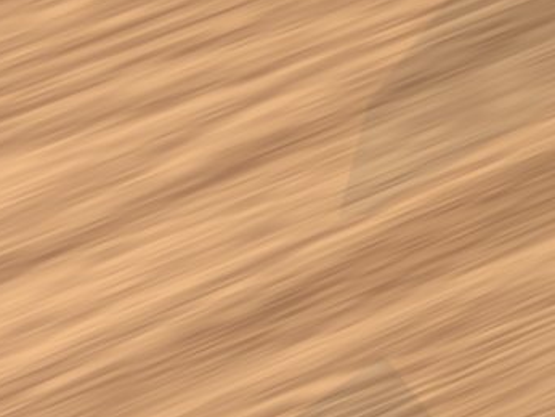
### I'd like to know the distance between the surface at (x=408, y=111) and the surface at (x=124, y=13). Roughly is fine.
It's about 6 centimetres.

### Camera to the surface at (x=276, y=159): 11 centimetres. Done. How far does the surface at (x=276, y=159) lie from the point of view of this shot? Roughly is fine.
According to the information above, 11 centimetres.

